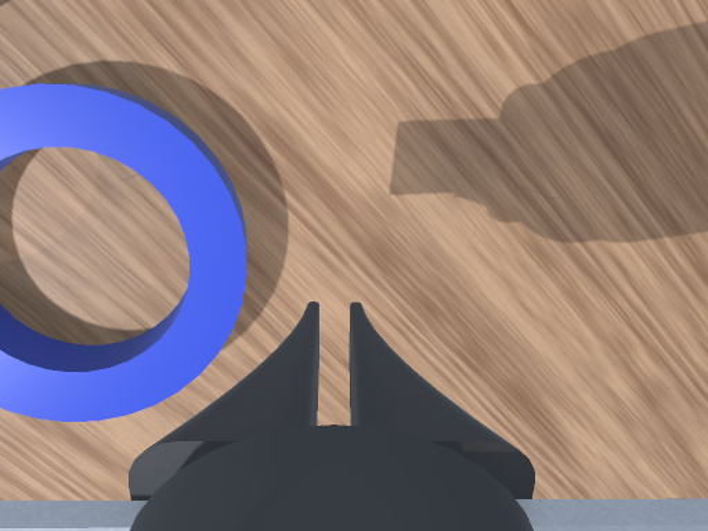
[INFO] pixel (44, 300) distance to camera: 240 mm
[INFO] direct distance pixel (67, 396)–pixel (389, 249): 126 mm
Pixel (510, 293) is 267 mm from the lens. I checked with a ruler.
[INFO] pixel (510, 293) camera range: 267 mm
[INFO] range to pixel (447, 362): 271 mm
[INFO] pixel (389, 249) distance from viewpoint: 254 mm
